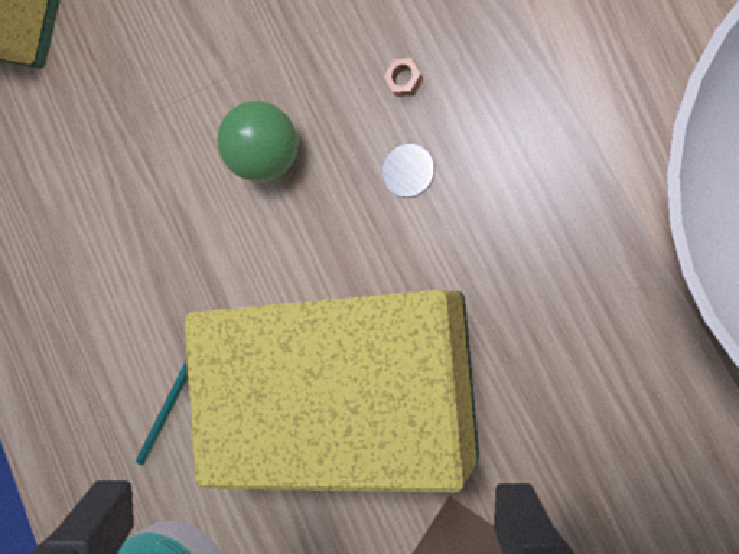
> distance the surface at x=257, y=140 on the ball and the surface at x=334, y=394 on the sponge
about 0.101 meters
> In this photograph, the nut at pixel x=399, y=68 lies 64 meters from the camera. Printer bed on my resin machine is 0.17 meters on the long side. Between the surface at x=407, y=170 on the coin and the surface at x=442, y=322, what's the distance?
about 0.072 meters
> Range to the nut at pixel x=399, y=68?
It looks closer to 0.246 meters, so I'd double-check that 64 meters.
